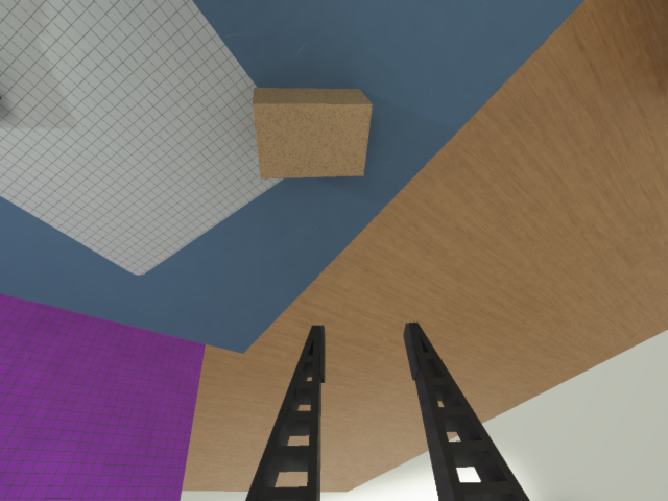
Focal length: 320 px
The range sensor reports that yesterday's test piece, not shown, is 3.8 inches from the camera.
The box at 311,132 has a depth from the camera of 10.1 inches.
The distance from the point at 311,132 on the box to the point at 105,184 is 8.2 inches.
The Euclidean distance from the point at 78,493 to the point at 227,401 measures 91.3 inches.
